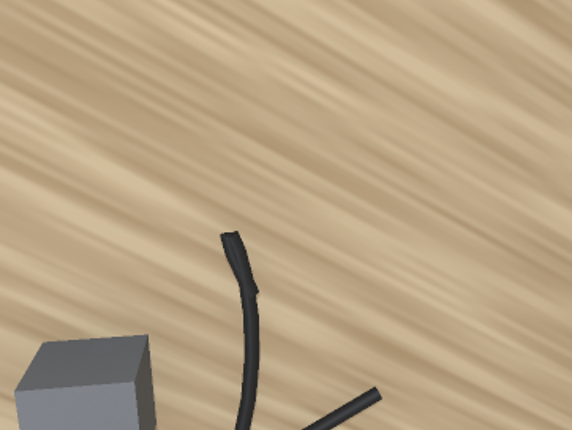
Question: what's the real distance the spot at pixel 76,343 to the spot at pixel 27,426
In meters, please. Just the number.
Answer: 0.026

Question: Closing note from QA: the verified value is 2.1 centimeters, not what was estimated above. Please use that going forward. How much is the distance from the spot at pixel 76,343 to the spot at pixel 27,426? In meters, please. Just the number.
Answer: 0.021

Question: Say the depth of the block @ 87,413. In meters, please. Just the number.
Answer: 0.15

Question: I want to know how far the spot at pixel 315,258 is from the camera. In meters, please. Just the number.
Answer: 0.166

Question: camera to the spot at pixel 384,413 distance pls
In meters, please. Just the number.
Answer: 0.177

